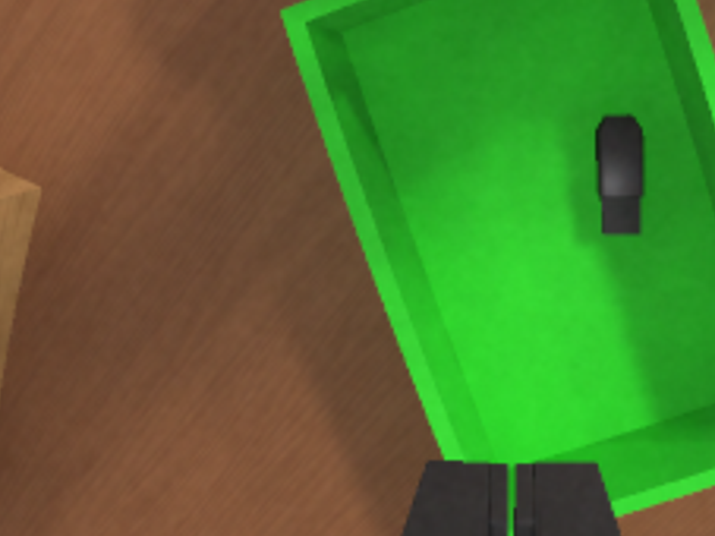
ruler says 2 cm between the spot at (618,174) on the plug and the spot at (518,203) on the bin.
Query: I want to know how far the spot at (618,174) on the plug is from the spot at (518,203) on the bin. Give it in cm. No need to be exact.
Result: 2 cm
